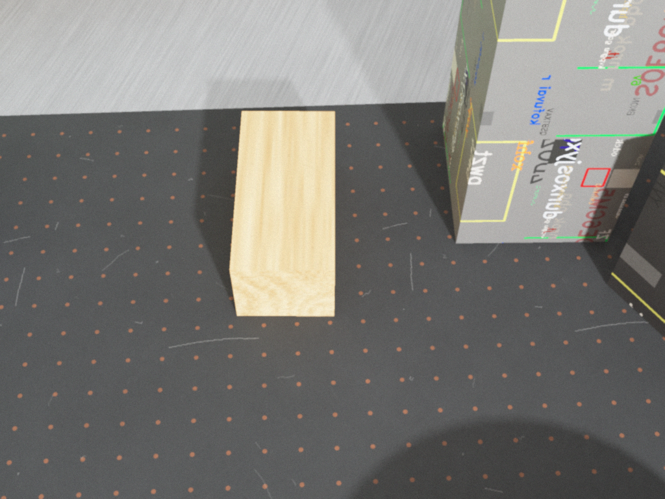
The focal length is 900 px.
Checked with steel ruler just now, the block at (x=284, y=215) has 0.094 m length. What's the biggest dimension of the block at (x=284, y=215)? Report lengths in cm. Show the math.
Real span = 9.4 cm (as stated)
There's nothing to calculate: the length is 9.4 cm.
